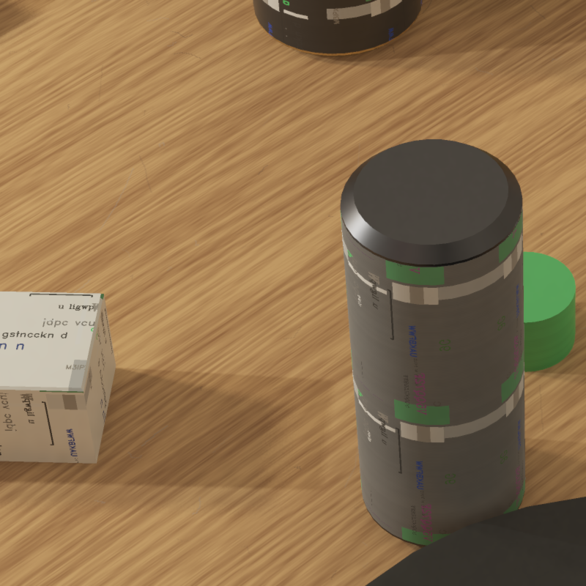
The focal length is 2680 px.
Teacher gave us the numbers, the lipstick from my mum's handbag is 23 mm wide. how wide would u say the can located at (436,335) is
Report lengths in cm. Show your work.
Depth: about 80.4 cm
Opposite edges: (351, 348), (523, 335)
Span in the image = sqrt((523 - 351)^2 + (348 - 335)^2) = 172 px
Actual span = depth * span in the image / focal length = 80.4 * 172 / 2680 = 5.2 cm
